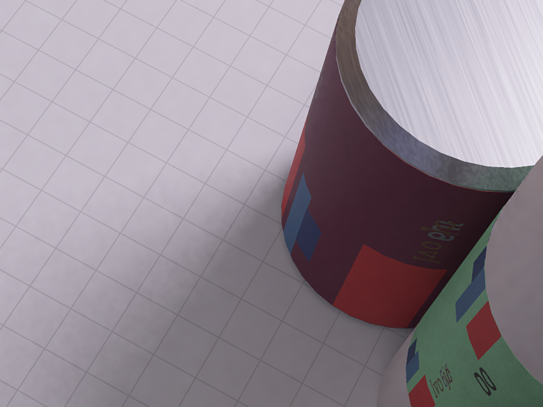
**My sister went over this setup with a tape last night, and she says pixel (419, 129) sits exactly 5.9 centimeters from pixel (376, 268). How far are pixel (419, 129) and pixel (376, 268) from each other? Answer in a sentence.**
Between pixel (419, 129) and pixel (376, 268), the distance is 5.9 centimeters.

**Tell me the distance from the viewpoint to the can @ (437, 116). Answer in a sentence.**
The can @ (437, 116) is at a depth of 24.6 centimeters.

